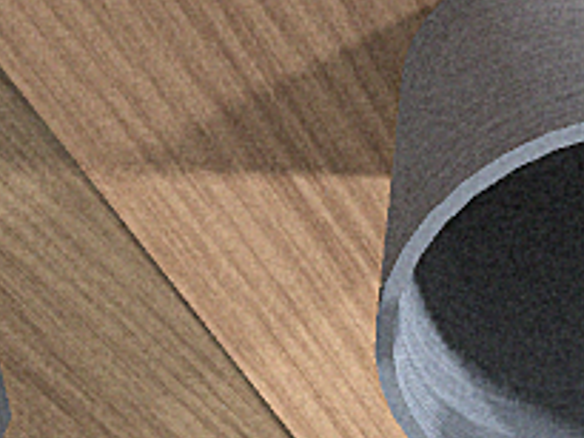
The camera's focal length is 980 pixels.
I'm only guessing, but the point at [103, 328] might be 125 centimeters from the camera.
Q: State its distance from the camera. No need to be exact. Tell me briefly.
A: Approximately 29 centimeters.
